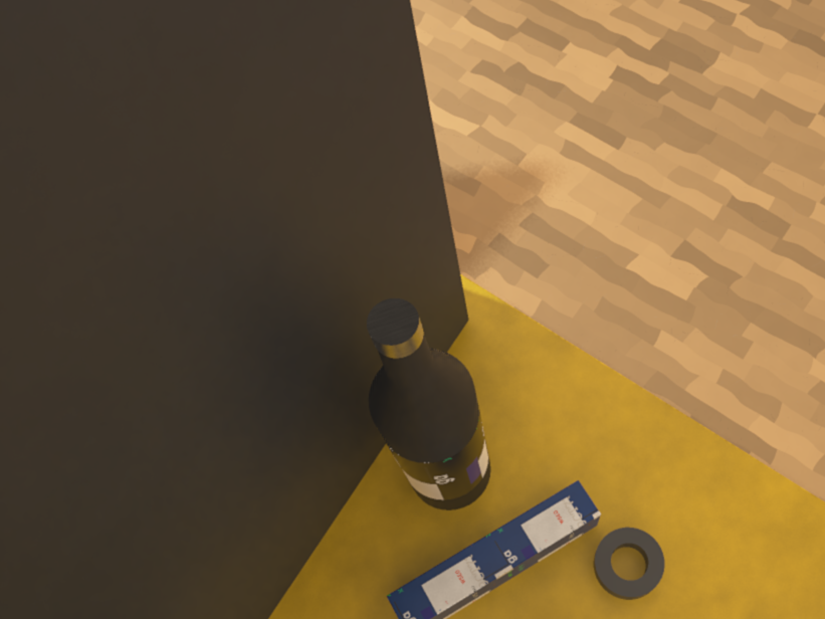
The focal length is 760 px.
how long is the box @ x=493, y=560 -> That's around 7.3 inches.
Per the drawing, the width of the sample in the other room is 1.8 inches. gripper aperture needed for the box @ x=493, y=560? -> It measures about 1.6 inches.
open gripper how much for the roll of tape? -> 2.4 inches, roughly.
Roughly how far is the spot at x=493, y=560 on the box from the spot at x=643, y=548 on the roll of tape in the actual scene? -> I get 5.2 inches.
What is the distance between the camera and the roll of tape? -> About 26 inches.
